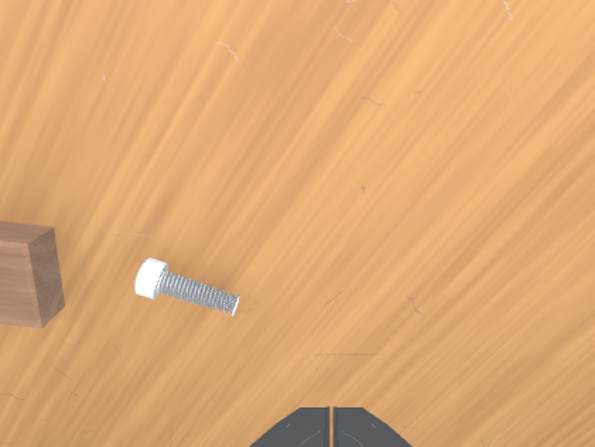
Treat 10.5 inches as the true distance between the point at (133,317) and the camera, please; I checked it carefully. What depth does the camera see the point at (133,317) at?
10.5 inches.
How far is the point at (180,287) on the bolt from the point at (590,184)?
8.7 inches
